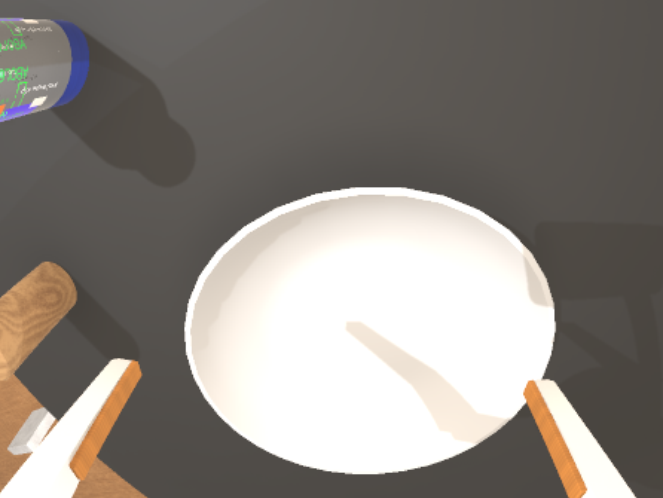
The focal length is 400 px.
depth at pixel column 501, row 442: 26 cm
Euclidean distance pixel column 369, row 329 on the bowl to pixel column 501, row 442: 16 cm
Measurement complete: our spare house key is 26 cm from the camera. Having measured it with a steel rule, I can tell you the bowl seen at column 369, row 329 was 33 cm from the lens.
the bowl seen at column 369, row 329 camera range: 33 cm
